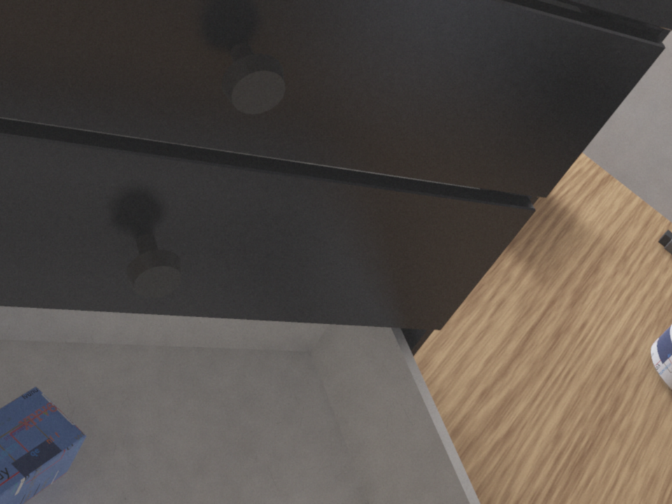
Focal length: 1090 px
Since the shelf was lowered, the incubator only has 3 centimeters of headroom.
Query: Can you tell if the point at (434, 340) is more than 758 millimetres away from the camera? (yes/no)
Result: yes
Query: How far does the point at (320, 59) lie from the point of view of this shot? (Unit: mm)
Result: I'd estimate 499 millimetres.
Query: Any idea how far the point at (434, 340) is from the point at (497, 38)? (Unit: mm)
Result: Roughly 428 millimetres.
